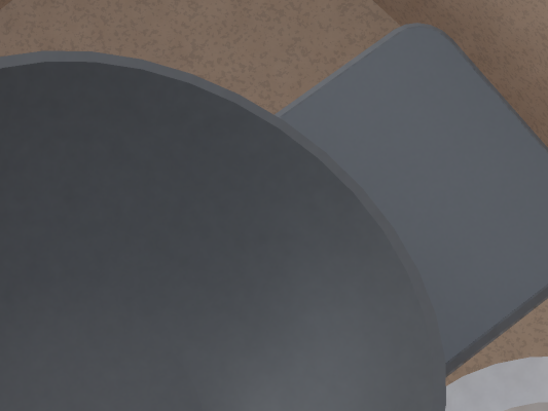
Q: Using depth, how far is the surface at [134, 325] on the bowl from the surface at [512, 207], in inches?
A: Approximately 3.8 inches.
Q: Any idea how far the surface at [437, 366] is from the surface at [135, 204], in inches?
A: Approximately 3.2 inches.
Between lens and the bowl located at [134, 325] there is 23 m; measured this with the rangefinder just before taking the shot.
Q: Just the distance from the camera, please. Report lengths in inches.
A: Roughly 22.6 inches. The 23 m figure must have the wrong number or unit.
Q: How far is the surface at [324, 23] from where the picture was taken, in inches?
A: Approximately 27.8 inches.
